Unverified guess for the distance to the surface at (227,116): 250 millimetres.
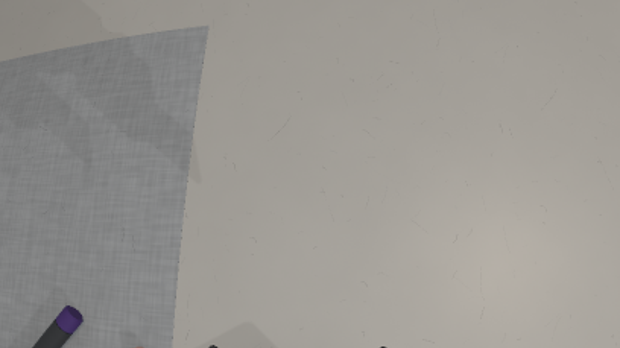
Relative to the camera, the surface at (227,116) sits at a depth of 278 millimetres.
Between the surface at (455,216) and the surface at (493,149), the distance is 41 millimetres.
